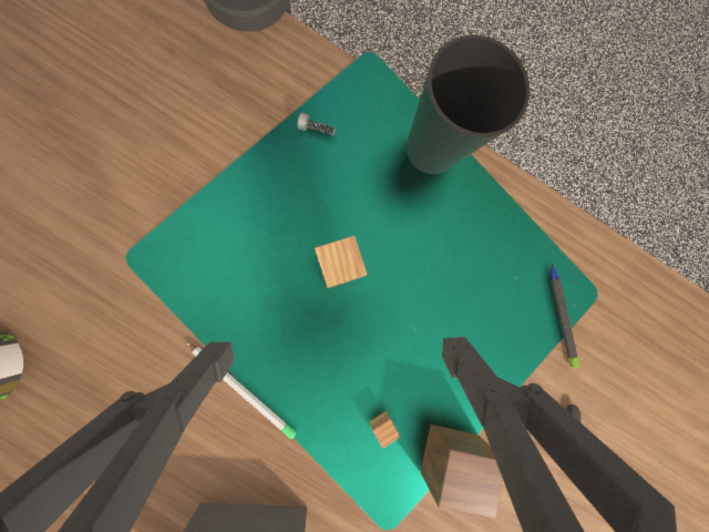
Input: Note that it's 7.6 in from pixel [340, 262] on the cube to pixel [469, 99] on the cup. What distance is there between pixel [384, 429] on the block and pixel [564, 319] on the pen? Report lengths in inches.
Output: 8.6 in
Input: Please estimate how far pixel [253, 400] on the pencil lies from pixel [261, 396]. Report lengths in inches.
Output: 0.4 in
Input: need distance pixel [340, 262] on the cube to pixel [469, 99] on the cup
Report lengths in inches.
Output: 7.6 in
